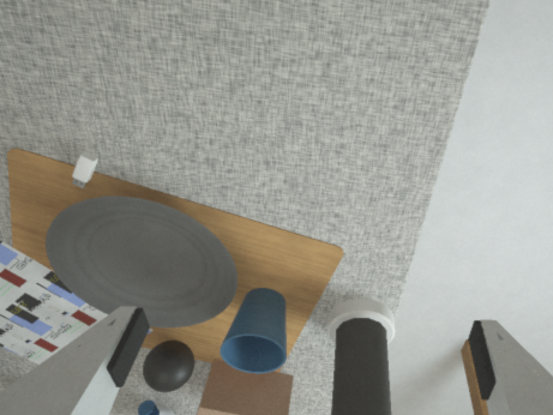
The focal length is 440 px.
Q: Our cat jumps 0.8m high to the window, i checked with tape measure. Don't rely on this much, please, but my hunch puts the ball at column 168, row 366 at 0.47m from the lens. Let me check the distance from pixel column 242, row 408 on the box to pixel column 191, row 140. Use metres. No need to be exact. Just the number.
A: 0.4
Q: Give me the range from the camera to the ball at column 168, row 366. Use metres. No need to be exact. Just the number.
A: 0.62
